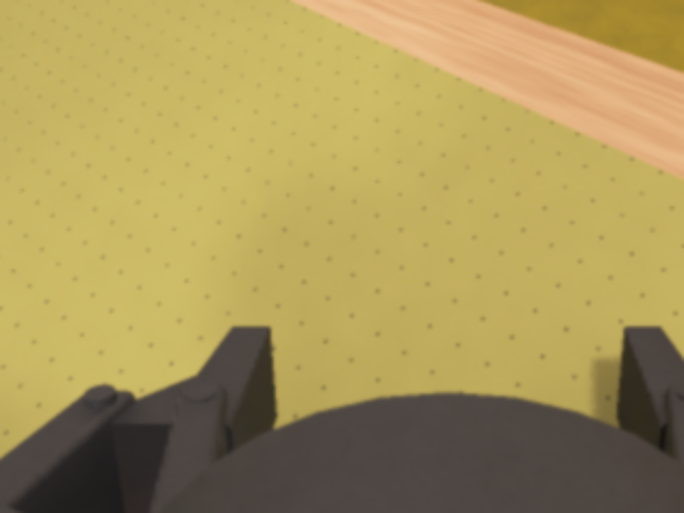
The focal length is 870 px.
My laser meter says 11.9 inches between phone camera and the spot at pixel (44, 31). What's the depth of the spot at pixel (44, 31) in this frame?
11.9 inches.

